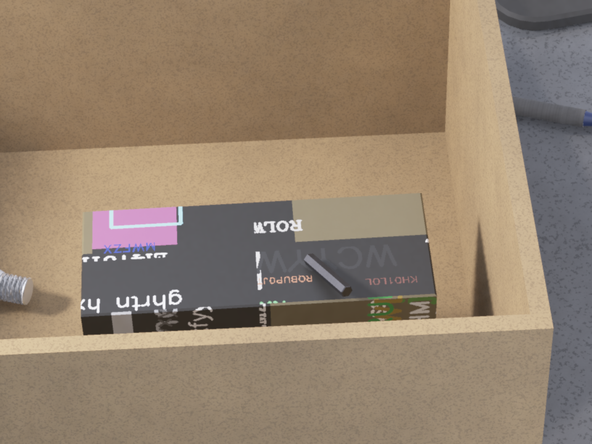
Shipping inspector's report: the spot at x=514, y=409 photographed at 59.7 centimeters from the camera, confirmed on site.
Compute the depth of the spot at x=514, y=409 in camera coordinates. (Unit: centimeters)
59.7
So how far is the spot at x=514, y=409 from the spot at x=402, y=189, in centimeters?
20.5
